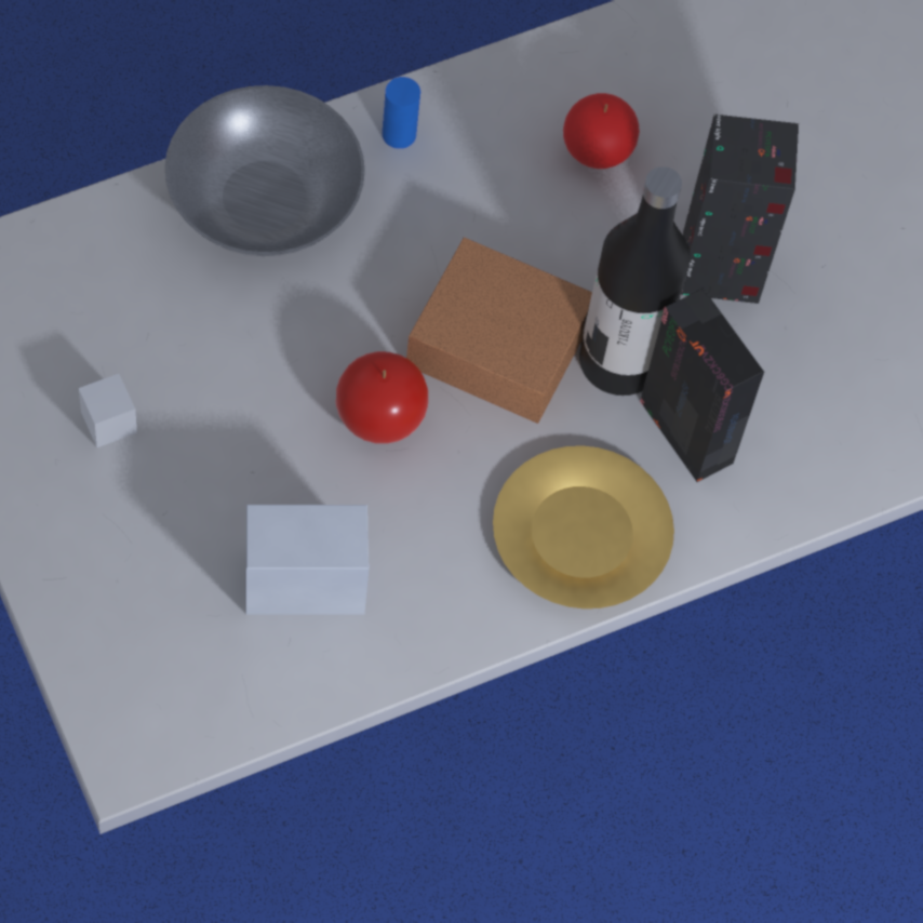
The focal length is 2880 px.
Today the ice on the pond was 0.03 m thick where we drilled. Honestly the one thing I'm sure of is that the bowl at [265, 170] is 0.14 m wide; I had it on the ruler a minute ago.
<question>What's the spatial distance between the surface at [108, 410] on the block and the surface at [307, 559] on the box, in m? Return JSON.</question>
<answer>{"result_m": 0.19}</answer>
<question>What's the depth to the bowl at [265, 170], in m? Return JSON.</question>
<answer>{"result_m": 2.06}</answer>
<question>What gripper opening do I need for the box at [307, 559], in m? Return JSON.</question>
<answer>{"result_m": 0.08}</answer>
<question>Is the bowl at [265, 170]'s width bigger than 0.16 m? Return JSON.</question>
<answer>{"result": false}</answer>
